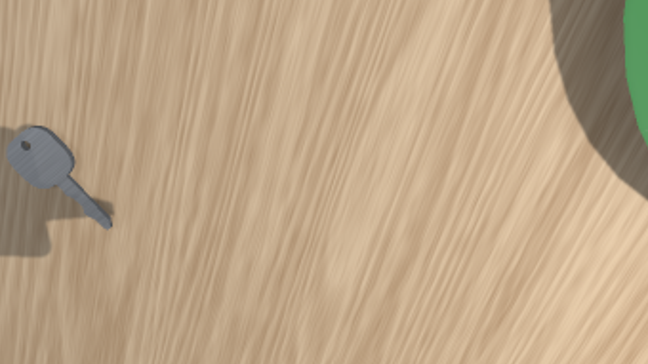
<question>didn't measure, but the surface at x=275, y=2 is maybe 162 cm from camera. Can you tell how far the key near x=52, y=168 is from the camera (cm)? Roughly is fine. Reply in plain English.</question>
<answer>The key near x=52, y=168 has a depth from the camera of 22 cm.</answer>
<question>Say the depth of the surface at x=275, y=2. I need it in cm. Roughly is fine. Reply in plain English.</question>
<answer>Relative to the camera, the surface at x=275, y=2 sits at a depth of 19 cm.</answer>
